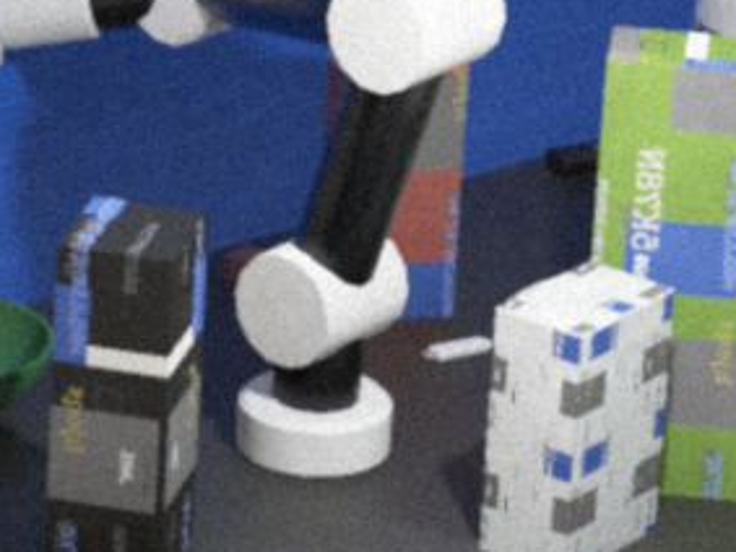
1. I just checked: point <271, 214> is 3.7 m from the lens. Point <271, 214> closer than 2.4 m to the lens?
No.
